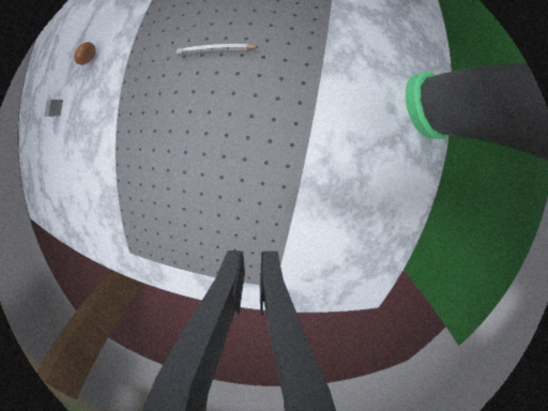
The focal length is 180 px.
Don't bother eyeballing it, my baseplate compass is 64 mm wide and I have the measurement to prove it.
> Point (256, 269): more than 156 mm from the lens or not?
yes
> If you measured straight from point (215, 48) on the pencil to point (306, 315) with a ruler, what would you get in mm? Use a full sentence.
Taking depth into account, point (215, 48) on the pencil and point (306, 315) are 1676 mm apart.
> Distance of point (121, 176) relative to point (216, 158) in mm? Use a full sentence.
The vector from point (216, 158) to point (121, 176) has a length of 147 mm.
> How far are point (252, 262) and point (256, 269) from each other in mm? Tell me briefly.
Straight-line distance, point (252, 262) to point (256, 269): 12 mm.
